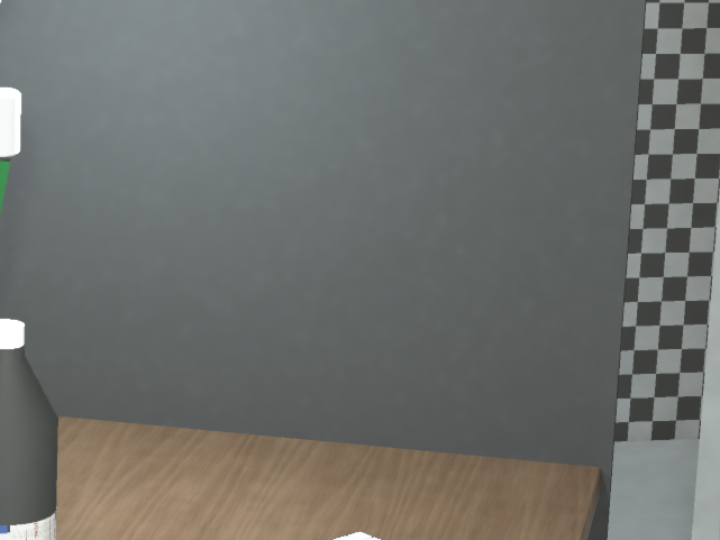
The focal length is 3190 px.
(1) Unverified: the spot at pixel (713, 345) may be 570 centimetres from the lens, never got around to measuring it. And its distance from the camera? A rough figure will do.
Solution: The spot at pixel (713, 345) sits about 436 centimetres away.
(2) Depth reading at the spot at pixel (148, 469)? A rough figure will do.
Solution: It's about 319 centimetres away.
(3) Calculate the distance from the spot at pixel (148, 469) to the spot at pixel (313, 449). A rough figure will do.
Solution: approx 19 centimetres
